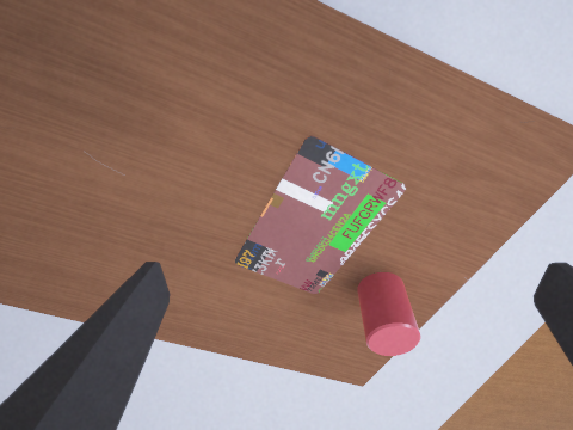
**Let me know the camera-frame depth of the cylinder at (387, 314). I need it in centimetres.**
It's about 16.2 cm away.

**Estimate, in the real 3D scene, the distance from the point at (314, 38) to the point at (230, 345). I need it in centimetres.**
About 19.8 cm, straight-line.

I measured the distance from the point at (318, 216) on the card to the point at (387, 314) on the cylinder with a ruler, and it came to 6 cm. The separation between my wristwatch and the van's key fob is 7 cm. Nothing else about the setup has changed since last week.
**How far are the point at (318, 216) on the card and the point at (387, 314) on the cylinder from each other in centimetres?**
It comes to 6 cm.

